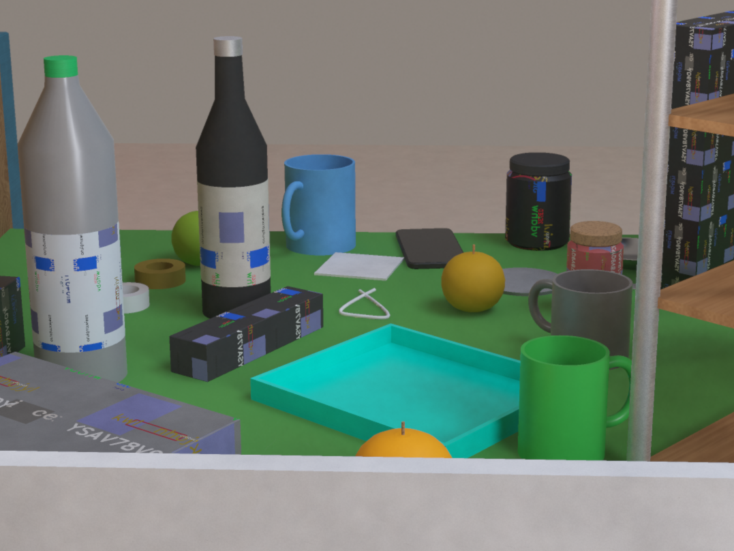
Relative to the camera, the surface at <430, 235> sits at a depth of 183.3 centimeters.
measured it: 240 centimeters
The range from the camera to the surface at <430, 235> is 240 centimeters.
